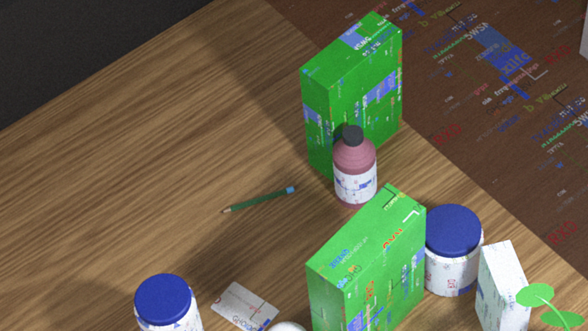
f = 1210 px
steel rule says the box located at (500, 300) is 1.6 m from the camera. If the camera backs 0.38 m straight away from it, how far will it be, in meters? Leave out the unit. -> 1.98
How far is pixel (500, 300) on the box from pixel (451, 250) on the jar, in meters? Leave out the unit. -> 0.13
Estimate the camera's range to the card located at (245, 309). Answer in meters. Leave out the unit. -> 1.81
